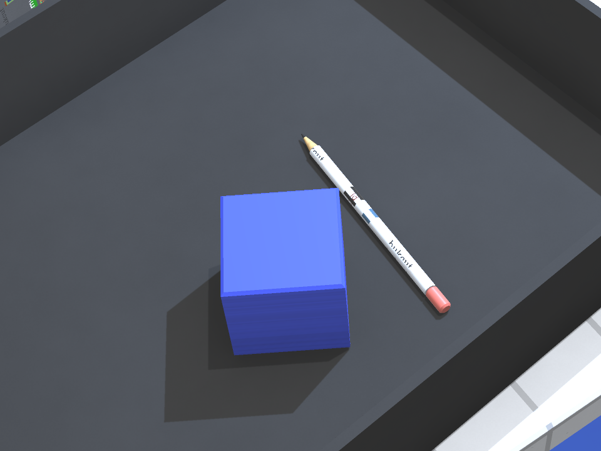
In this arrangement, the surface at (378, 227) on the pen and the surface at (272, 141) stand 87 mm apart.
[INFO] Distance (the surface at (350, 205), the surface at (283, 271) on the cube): 101 mm
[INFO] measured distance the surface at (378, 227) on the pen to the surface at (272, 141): 87 mm
